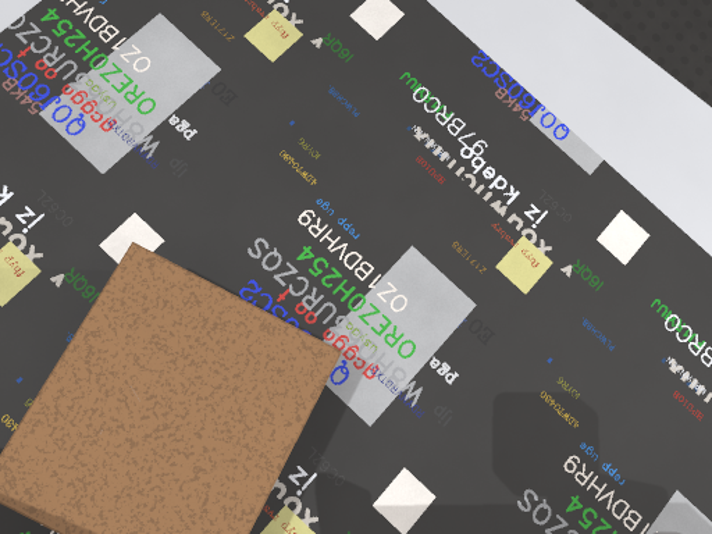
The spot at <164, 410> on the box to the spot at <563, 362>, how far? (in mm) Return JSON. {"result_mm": 182}
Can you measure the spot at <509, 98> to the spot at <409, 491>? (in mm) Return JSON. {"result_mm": 196}
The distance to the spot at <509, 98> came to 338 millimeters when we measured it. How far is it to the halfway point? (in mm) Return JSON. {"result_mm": 169}
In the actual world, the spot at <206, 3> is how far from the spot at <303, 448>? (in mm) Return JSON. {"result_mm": 216}
